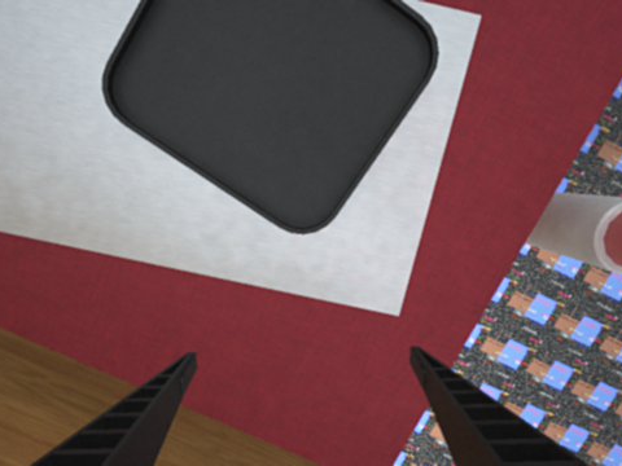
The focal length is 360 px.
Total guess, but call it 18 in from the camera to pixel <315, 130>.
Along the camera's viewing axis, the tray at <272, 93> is 16.2 in out.
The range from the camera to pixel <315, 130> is 16.5 in.
